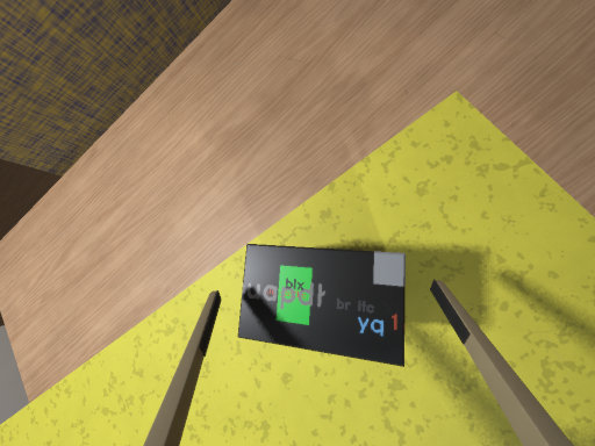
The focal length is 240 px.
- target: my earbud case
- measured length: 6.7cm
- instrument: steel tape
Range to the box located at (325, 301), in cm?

10.5

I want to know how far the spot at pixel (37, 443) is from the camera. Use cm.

23.3

